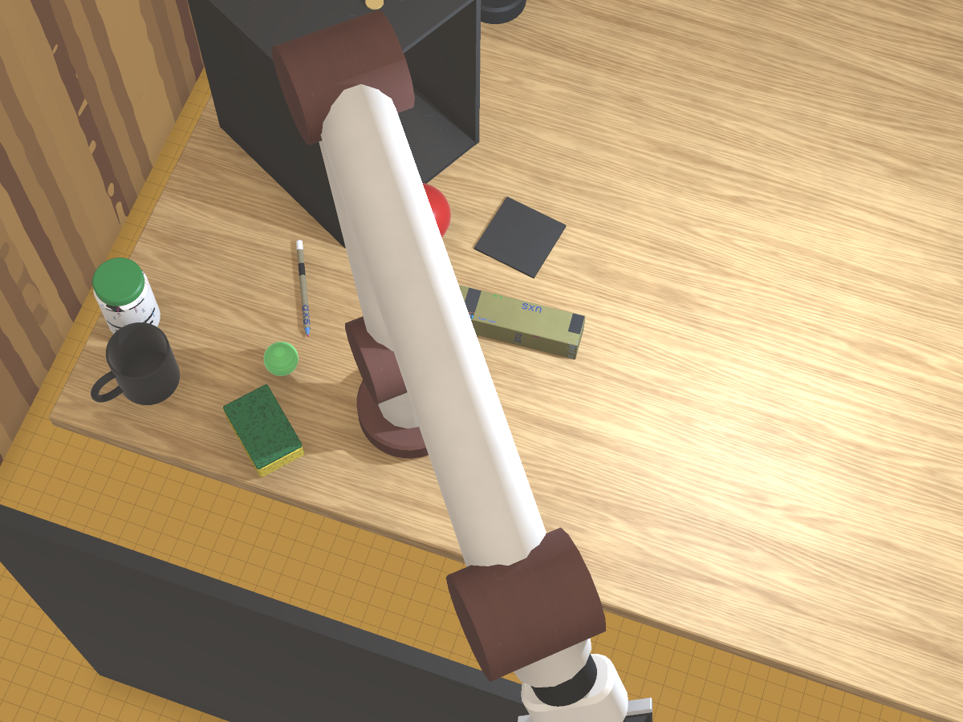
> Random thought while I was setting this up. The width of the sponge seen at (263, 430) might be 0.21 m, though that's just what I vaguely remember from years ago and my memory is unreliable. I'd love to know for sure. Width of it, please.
roughly 0.06 m
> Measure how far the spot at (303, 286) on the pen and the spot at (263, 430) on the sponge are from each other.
roughly 0.22 m
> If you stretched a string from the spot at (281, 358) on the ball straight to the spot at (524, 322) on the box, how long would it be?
roughly 0.31 m
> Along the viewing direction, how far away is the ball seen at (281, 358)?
roughly 1.96 m
